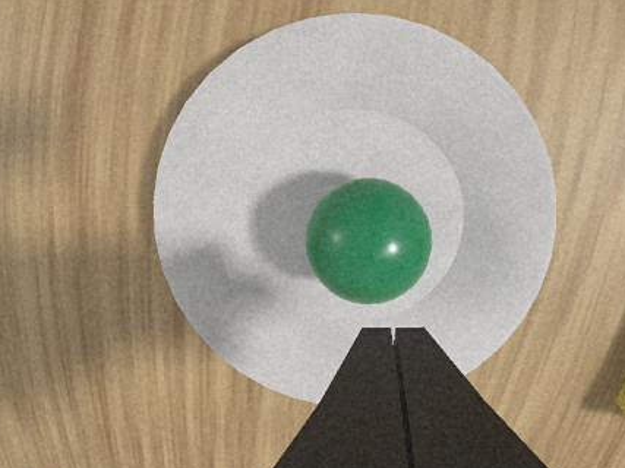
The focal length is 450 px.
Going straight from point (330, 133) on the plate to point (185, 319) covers 4 inches.
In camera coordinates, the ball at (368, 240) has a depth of 5 inches.
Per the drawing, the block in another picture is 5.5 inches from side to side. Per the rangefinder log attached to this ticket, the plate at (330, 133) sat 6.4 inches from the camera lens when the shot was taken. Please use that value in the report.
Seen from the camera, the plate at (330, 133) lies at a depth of 6.4 inches.
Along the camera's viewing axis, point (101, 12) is 6.4 inches out.
